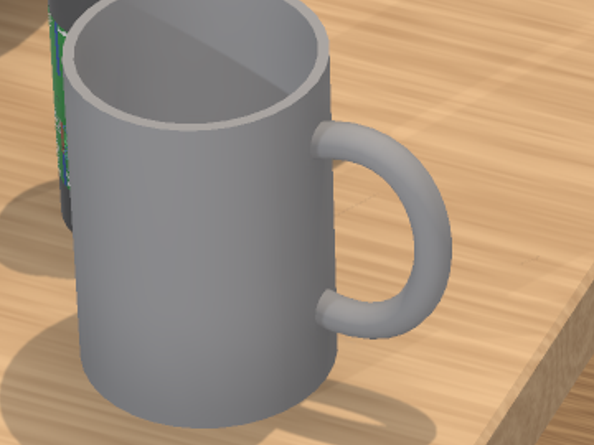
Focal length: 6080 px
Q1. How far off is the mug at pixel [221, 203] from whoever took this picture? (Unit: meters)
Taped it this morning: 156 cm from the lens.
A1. 1.56m

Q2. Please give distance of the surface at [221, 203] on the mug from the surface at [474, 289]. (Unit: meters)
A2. About 0.11m

